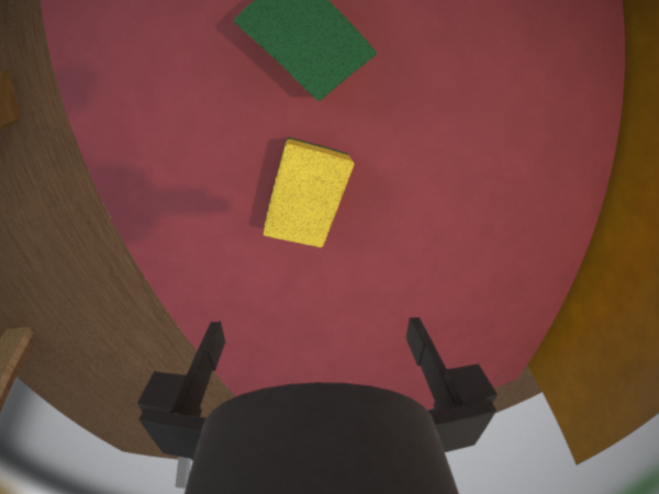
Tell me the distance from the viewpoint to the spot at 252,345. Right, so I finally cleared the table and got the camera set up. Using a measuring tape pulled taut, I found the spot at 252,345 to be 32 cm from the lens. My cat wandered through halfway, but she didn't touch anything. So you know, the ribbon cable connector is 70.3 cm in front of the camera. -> The spot at 252,345 sits 32 cm from the camera.
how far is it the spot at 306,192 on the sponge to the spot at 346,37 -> As the crow flies, the spot at 306,192 on the sponge to the spot at 346,37 is 10.5 cm.
